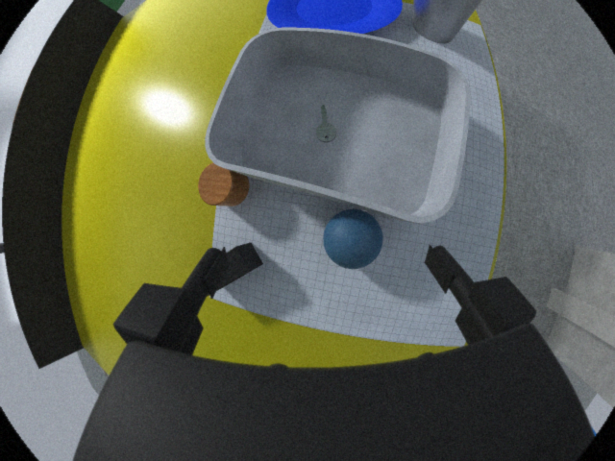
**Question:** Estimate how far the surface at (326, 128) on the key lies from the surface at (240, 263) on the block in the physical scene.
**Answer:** Straight line: 172 mm.

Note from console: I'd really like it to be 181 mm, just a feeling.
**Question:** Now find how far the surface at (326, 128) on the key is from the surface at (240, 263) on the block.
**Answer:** My estimate is 172 mm.

